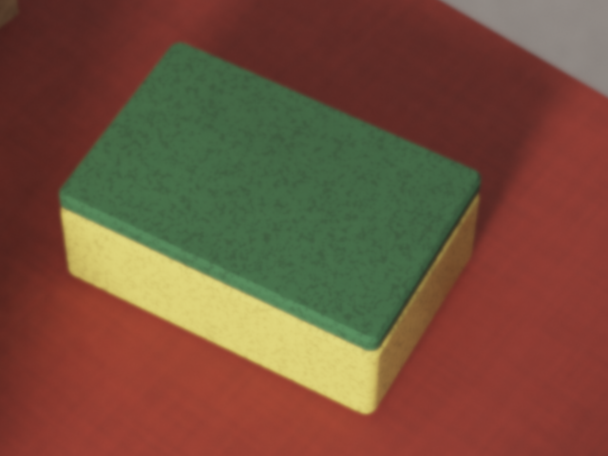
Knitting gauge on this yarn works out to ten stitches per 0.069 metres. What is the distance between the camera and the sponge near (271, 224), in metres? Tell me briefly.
Maybe 0.524 metres.
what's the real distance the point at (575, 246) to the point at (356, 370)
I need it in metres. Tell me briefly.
About 0.079 metres.
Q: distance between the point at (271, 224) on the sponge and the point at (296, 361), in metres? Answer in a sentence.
I'd say 0.034 metres.
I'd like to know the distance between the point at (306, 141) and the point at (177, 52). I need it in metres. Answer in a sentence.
It comes to 0.043 metres.
